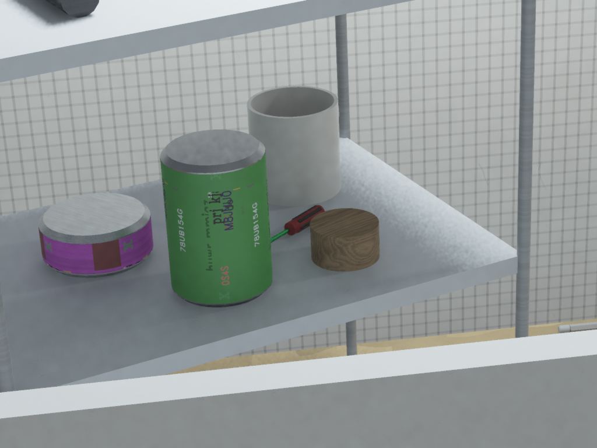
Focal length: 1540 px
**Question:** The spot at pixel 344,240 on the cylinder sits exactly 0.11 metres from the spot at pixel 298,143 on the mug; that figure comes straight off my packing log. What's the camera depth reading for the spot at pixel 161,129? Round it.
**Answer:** 1.44 metres

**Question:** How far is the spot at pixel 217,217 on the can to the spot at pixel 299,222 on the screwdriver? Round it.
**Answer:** 0.13 metres

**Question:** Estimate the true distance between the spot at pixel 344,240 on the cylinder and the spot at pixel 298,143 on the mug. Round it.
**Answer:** 0.11 metres

